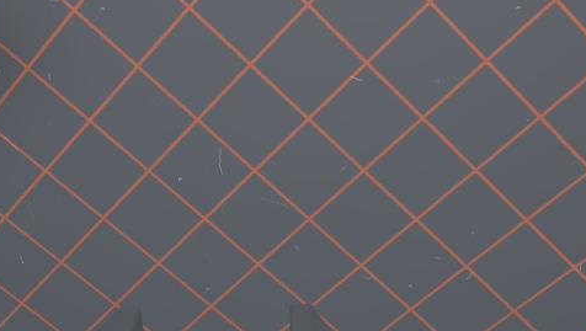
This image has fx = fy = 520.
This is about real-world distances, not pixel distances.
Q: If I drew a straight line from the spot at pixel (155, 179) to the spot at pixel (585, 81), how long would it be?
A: 7 inches.
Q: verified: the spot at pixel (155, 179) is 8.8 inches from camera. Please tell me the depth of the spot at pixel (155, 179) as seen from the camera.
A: 8.8 inches.
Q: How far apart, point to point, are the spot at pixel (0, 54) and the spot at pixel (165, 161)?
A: 3.1 inches.
